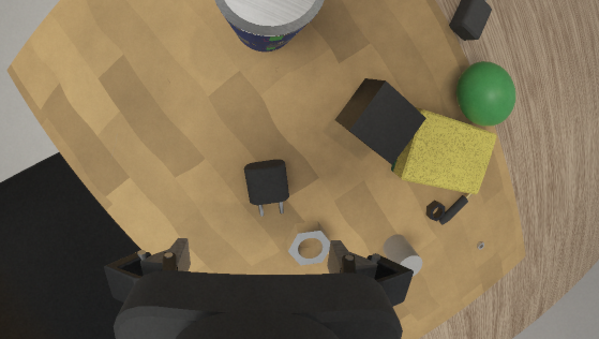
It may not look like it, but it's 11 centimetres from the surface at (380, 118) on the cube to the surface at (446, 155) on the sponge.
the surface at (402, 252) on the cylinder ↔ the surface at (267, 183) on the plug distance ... 19 centimetres
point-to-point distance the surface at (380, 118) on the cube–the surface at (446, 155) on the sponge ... 11 centimetres
